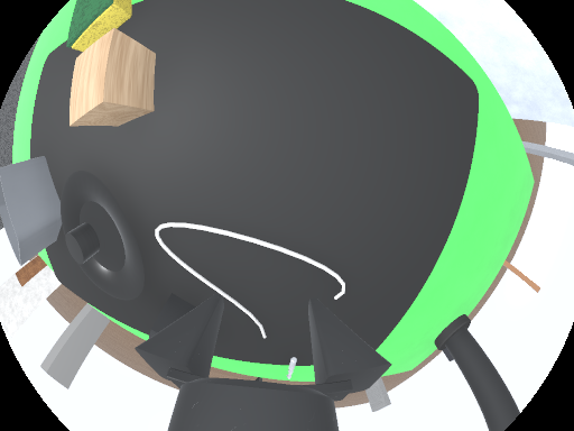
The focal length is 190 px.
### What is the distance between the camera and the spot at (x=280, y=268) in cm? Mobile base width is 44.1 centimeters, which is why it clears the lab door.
about 14.8 centimeters

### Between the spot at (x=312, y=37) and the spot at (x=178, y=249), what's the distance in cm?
about 19 centimeters

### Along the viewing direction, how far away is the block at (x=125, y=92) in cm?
about 6.6 centimeters

